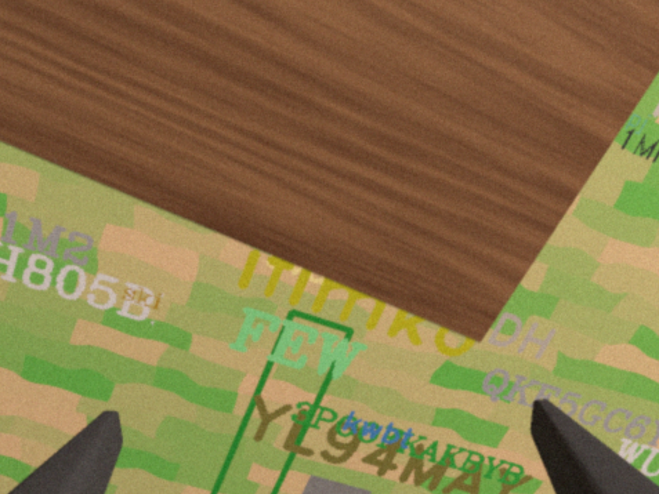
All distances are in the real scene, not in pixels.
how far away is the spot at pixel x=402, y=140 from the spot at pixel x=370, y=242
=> ~1.5 in
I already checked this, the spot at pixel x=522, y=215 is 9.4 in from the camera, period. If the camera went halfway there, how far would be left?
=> 4.7 in
